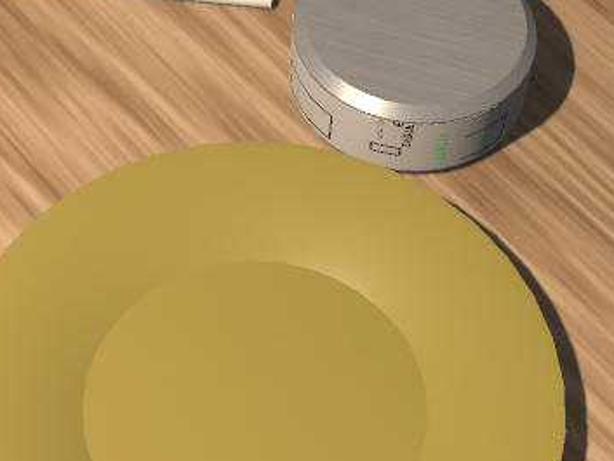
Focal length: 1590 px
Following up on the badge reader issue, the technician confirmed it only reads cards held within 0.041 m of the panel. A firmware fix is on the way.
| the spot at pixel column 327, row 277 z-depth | 0.524 m |
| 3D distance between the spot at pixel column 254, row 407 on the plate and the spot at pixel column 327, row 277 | 0.054 m |
